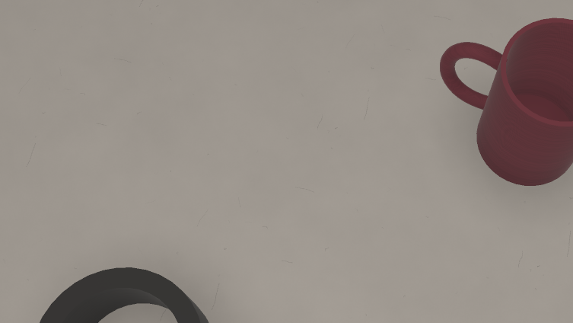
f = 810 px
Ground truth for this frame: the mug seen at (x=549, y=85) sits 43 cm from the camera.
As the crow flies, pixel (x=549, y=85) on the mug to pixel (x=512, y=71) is 3 cm.
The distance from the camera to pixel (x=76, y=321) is 40 cm.
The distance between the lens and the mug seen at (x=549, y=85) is 43 cm.
